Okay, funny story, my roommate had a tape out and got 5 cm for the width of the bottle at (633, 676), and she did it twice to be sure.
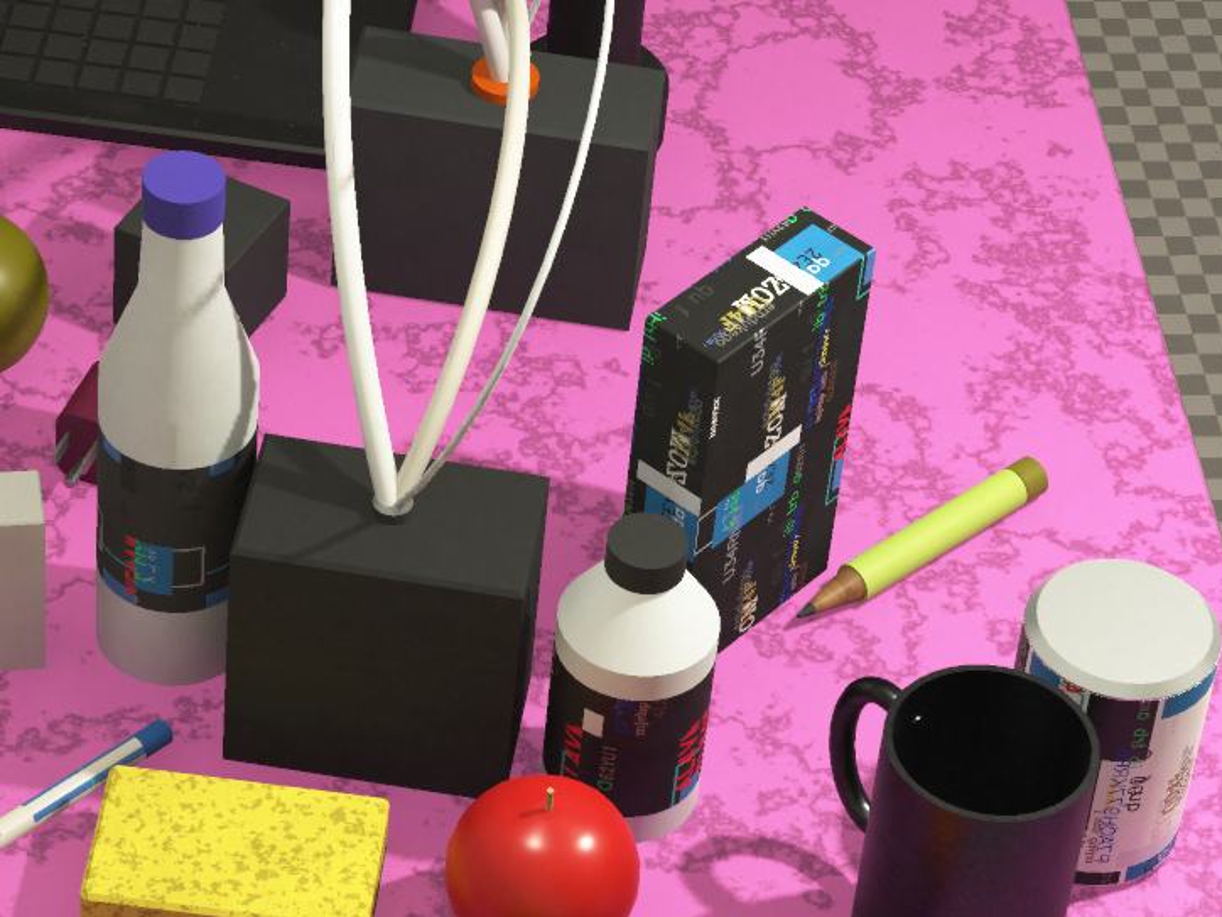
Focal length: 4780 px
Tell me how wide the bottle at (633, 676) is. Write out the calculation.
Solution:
True size = 5.0 cm (your figure)
There's nothing to calculate: the width is 5.0 cm.
